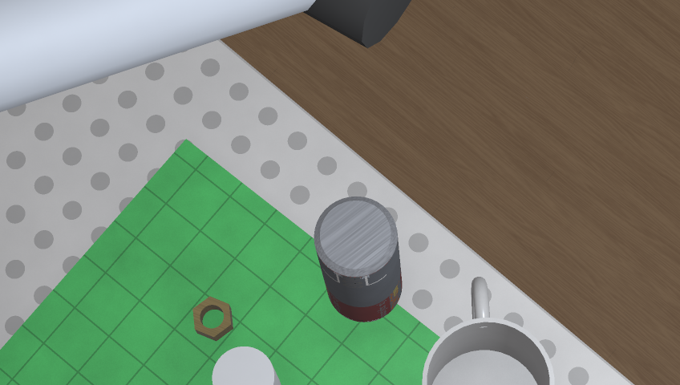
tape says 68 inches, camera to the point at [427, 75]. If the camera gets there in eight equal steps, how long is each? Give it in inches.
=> 8.5 inches
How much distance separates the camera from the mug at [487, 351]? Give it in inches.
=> 38.1 inches
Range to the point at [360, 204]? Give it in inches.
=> 34.8 inches
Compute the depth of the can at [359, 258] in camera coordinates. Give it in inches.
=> 34.5 inches
